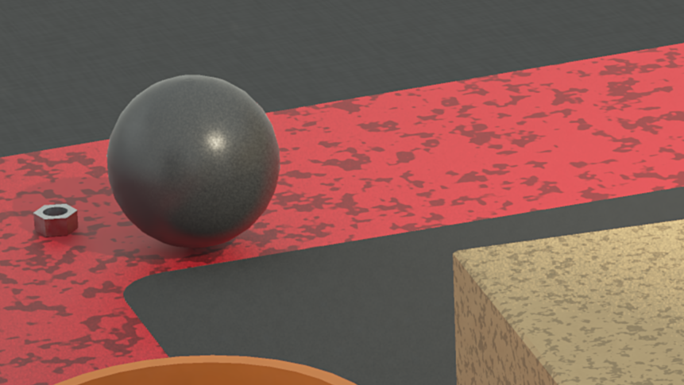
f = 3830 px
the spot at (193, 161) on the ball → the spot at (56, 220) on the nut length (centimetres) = 5
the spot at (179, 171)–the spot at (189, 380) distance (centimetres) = 27
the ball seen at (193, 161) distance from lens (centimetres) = 93
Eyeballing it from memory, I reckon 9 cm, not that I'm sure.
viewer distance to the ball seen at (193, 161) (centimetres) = 93
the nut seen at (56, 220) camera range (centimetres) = 97
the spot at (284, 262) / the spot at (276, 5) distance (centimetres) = 290
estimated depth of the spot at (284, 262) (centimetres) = 95
